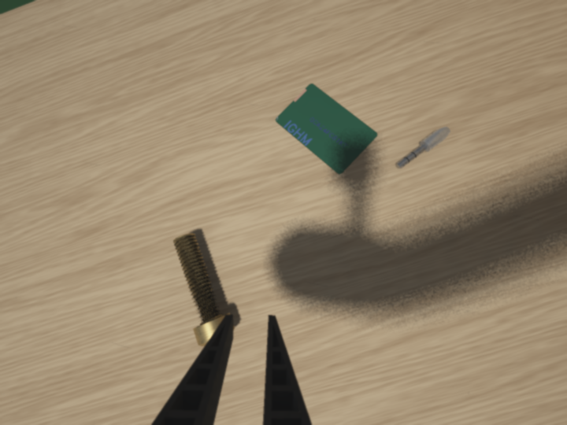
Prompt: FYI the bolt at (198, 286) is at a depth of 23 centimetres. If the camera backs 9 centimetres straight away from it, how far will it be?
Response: 32 centimetres.

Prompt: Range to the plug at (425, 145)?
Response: 24.6 centimetres.

